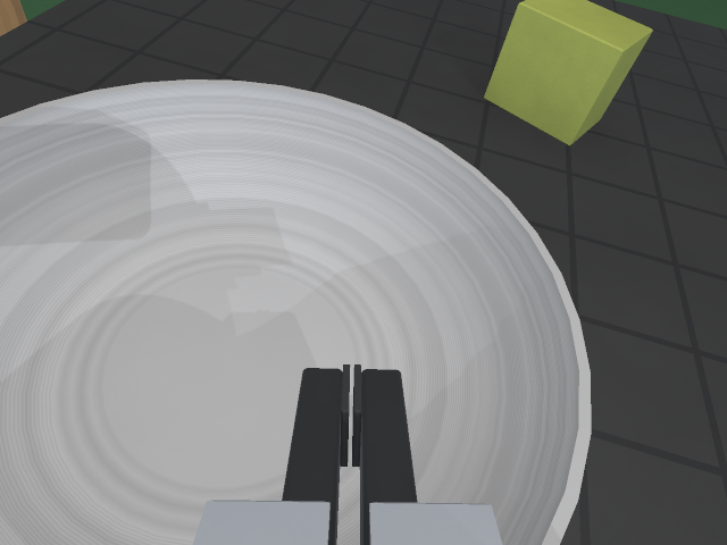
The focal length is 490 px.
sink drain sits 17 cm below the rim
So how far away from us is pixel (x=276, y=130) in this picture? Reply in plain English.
The camera sees pixel (x=276, y=130) at a depth of 19.4 cm.
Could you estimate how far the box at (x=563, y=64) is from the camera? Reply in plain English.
Seen from the camera, the box at (x=563, y=64) lies at a depth of 26.2 cm.
